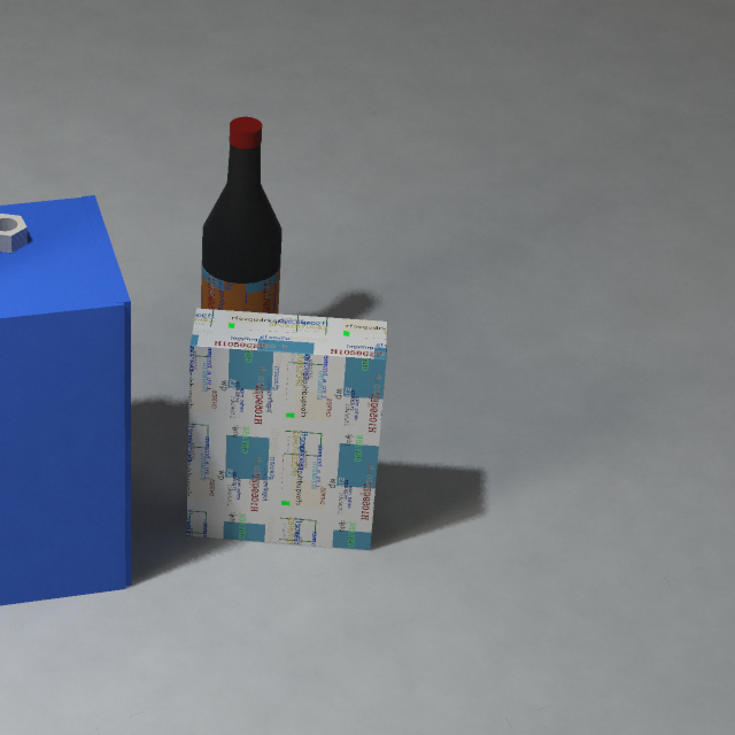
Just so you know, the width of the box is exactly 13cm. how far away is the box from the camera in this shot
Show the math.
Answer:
True size ≈ 13.0 cm, as given
Edge pixels: (188, 421), (380, 436)
Size in the image = sqrt((380 - 188)^2 + (436 - 421)^2) = 193 px
Focal length ≈ 2120 px
Depth = focal length * true size / size in the image = 2120 * 13.0 / 193 = 142.8 cm
